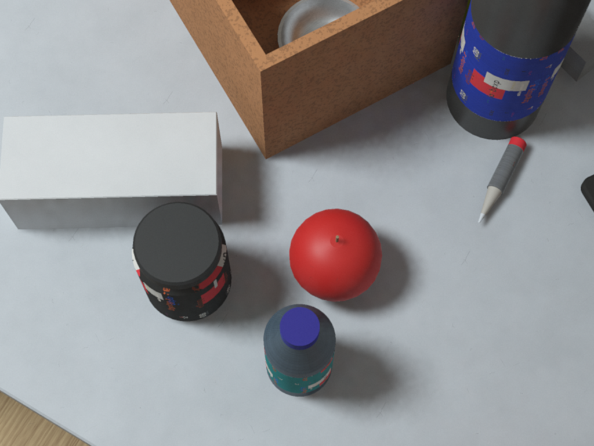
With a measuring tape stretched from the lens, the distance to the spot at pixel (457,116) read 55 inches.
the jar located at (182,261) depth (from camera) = 47.1 inches
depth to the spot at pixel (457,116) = 55 inches
